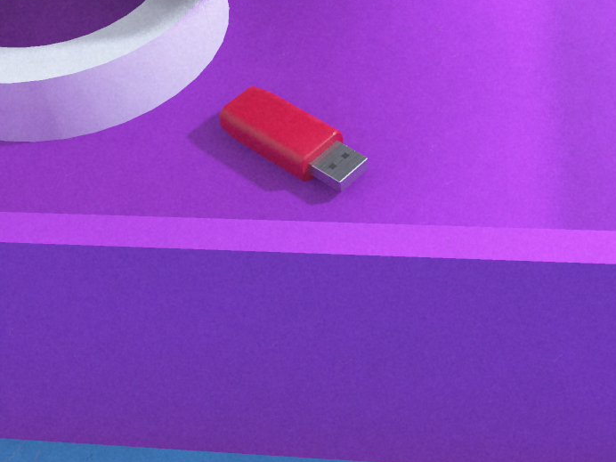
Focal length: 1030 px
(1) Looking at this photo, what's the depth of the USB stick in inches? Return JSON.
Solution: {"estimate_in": 11.6}
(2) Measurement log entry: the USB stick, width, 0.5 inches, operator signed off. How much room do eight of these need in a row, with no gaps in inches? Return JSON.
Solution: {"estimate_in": 4}
